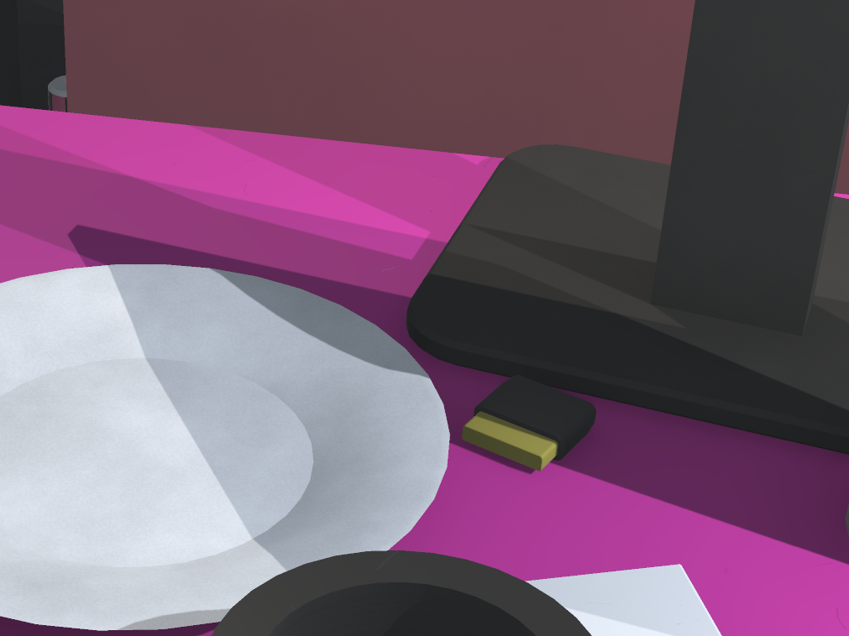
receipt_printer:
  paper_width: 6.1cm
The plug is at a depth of 63.9cm.
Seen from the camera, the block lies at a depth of 53.7cm.
